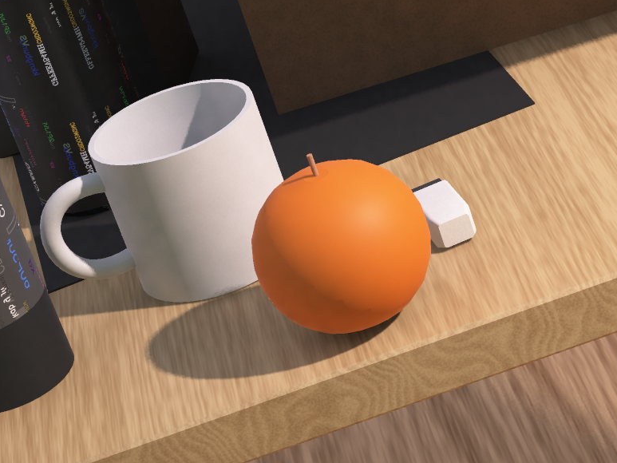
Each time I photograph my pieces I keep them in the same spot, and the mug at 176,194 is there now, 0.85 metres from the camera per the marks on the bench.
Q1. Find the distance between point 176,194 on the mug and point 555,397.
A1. 0.938 metres

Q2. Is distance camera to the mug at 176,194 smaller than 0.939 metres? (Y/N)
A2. Y

